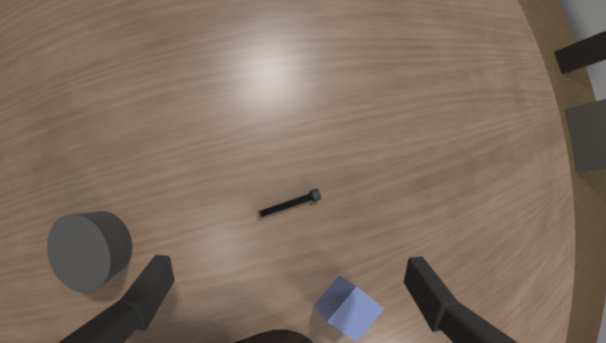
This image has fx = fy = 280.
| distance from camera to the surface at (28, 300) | 119 mm |
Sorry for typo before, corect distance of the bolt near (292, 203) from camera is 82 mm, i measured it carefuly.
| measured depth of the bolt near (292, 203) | 82 mm |
